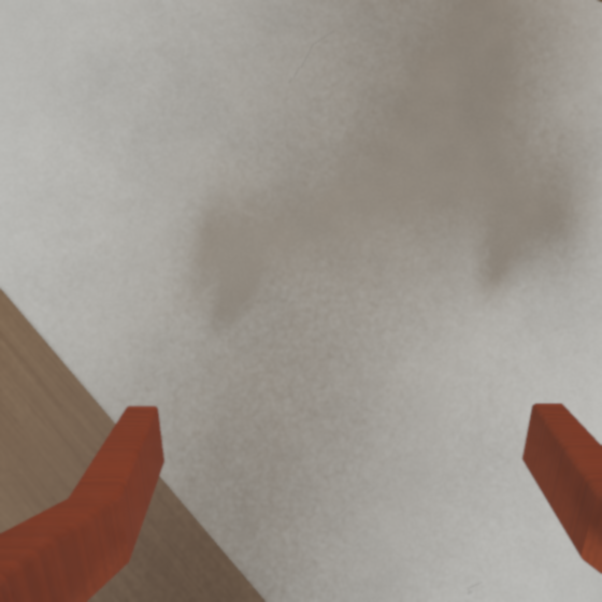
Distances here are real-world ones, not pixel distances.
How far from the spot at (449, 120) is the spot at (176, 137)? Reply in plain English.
Roughly 9.4 cm in a straight line.
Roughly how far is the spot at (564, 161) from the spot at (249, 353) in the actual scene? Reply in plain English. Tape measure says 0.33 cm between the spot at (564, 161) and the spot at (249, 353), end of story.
About 12.8 cm, going by the photo. Is 0.33 cm a typo?
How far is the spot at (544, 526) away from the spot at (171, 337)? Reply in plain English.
Approximately 12.7 cm.
